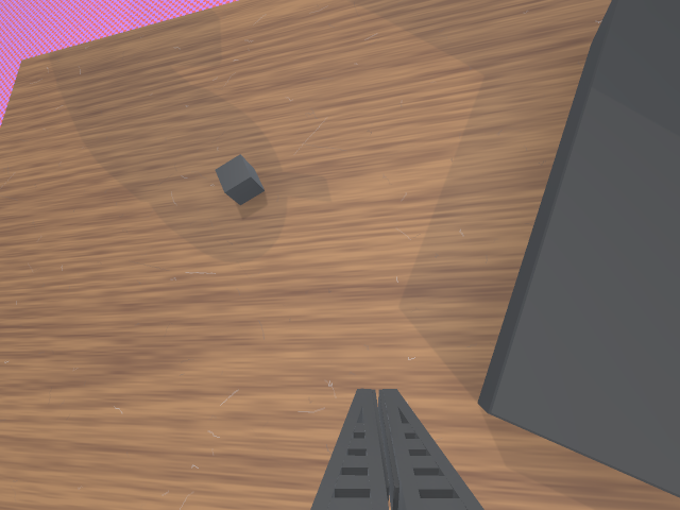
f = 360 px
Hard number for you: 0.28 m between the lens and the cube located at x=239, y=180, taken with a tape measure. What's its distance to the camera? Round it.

0.28 m

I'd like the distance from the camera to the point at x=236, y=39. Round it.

0.36 m

